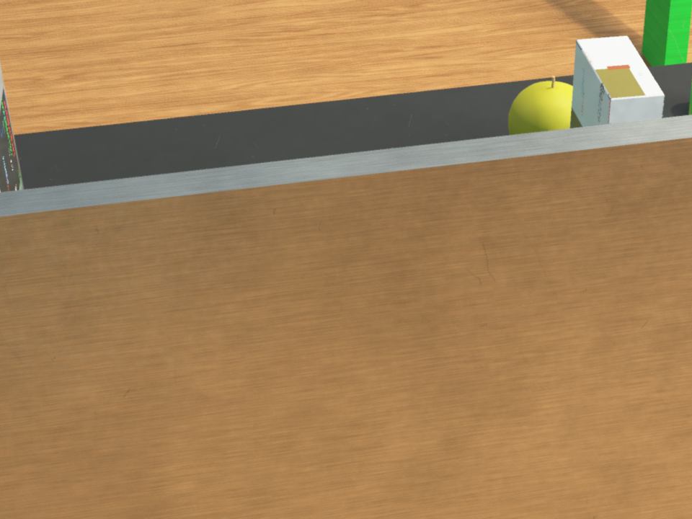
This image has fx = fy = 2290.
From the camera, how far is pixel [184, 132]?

around 76.8 inches

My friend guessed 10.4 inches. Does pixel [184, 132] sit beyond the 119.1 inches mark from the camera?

no

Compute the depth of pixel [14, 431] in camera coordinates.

around 41 inches

